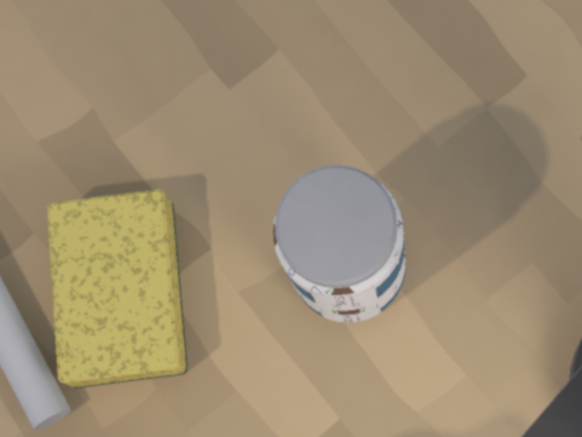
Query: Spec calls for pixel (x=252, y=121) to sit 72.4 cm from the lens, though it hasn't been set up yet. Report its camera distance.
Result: Estimated at 95.5 cm.
